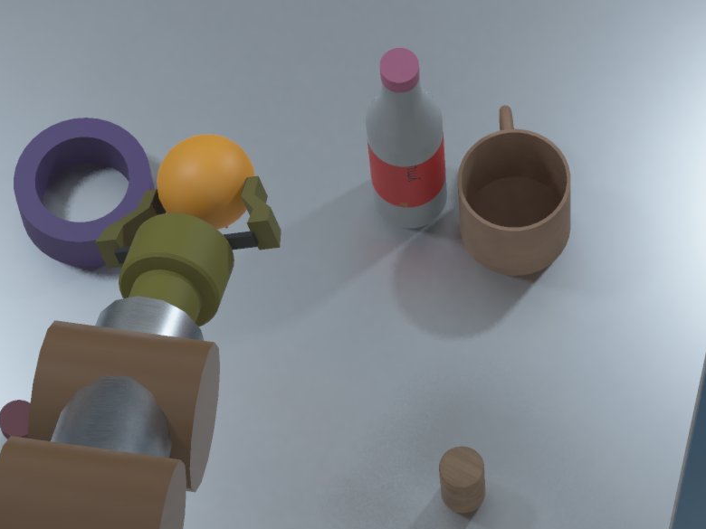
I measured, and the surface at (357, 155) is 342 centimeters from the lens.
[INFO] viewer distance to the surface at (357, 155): 342 centimeters
